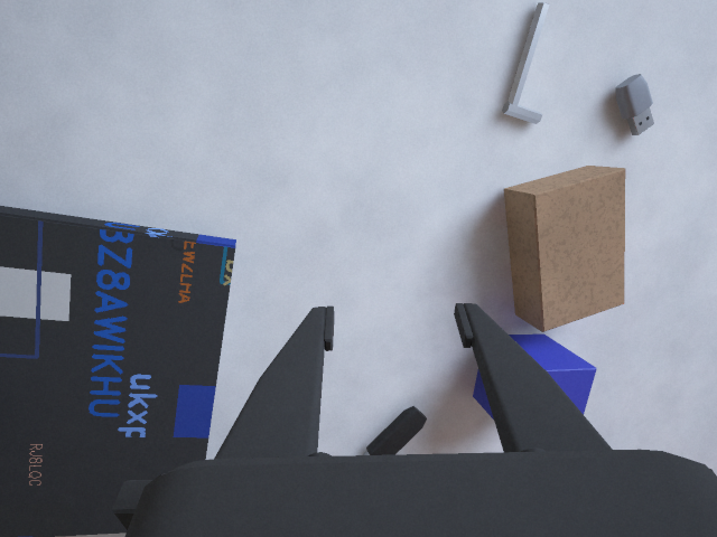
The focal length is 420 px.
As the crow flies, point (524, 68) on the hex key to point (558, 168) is 0.06 metres.
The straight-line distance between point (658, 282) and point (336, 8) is 0.268 metres.
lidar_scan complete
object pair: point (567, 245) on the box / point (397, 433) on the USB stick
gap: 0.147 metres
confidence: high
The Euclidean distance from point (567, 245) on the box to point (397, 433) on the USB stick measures 0.147 metres.
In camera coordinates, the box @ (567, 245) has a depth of 0.226 metres.
